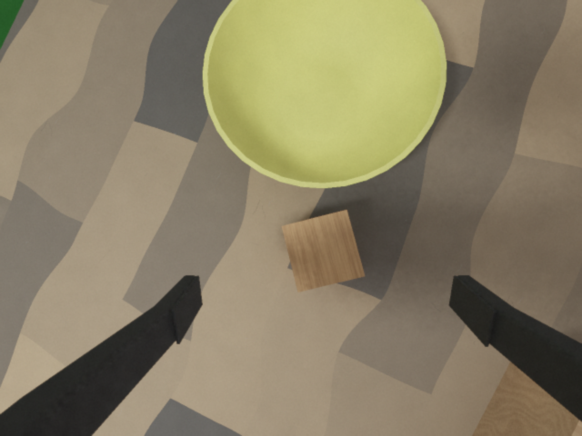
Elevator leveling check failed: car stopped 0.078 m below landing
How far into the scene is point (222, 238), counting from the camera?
0.203 m

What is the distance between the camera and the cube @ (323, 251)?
0.159 m

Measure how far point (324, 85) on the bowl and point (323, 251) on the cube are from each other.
0.126 m

